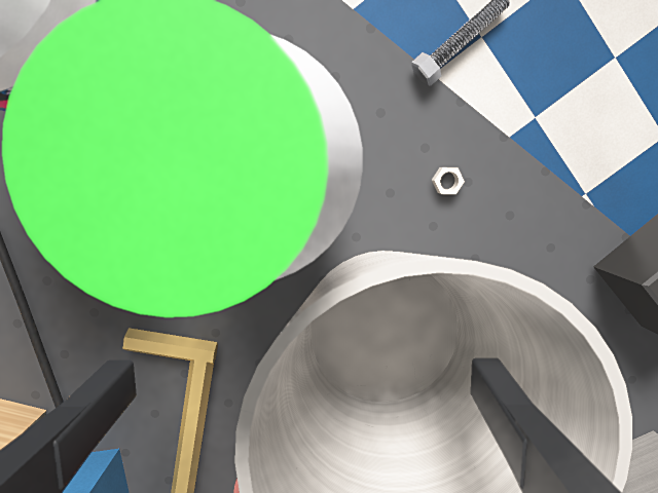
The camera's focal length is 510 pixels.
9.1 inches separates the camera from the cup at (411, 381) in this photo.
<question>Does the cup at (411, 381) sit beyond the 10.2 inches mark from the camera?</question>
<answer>no</answer>
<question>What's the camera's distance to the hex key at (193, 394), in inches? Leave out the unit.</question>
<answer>8.8</answer>
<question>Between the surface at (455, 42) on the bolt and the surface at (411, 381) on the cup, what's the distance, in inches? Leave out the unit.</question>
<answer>5.8</answer>
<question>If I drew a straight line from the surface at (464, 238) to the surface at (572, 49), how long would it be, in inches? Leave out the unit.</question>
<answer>3.6</answer>
